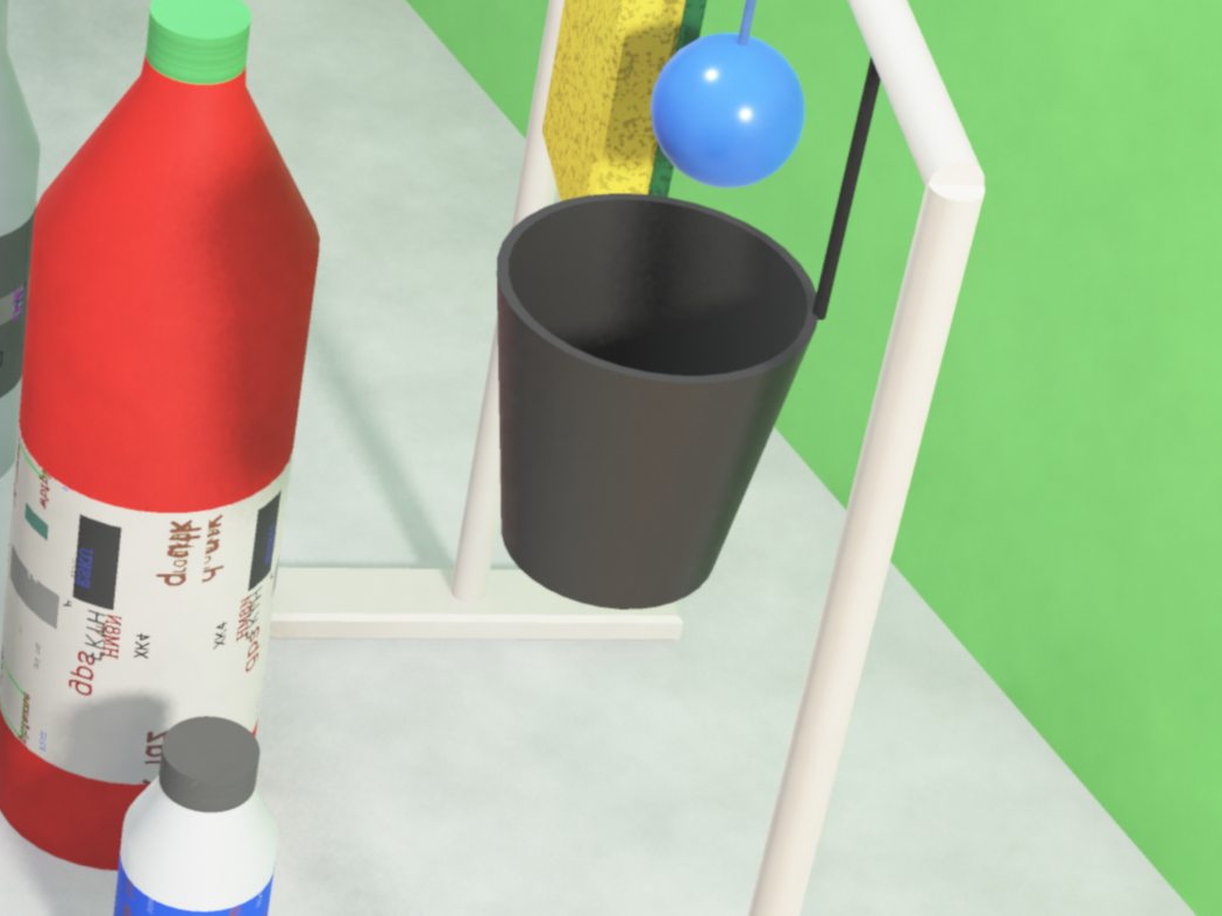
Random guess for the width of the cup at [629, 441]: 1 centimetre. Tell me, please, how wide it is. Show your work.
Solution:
Distance ≈ 94.9 cm
Endpoints: (499, 401), (784, 401)
Apparent size = 784 - 499 = 285 px
Focal length ≈ 3750 px
Actual size = distance * apparent size / focal length = 94.9 * 285 / 3750 = 7.2 cm
